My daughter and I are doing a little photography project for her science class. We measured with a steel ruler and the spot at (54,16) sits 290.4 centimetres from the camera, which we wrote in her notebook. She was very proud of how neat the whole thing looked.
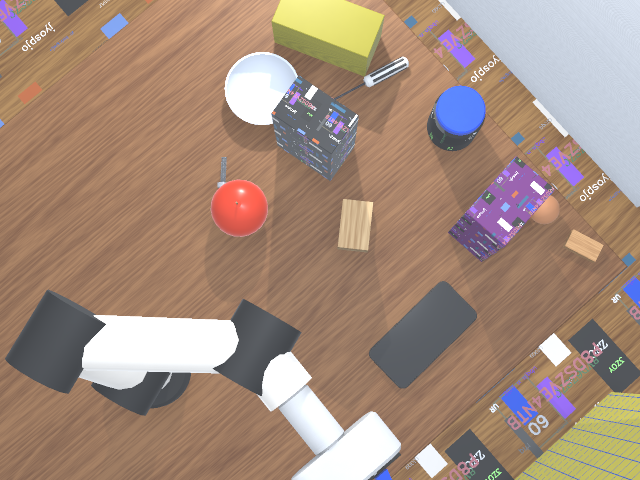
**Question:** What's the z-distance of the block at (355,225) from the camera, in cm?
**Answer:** about 181.1 centimetres

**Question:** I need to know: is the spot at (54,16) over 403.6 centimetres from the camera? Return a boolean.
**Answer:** false

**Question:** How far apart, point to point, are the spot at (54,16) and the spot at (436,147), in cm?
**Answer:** about 155 centimetres

